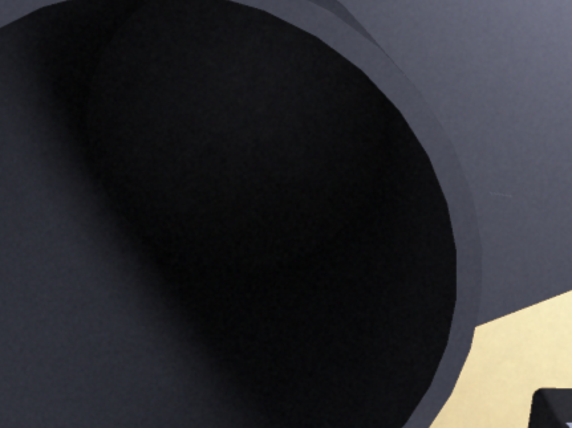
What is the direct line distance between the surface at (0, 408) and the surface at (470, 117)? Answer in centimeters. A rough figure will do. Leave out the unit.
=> 12
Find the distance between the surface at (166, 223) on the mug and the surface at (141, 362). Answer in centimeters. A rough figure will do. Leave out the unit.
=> 5
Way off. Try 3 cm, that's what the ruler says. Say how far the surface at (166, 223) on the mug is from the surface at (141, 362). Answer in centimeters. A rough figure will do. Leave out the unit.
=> 3
